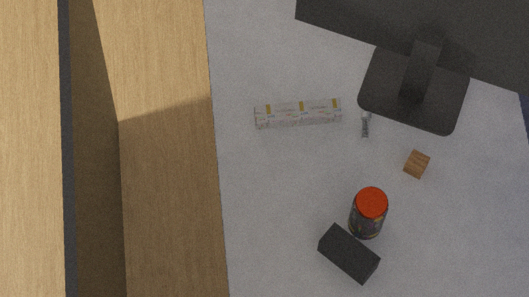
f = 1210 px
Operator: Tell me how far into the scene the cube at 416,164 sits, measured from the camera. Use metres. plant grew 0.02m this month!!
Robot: 2.52m
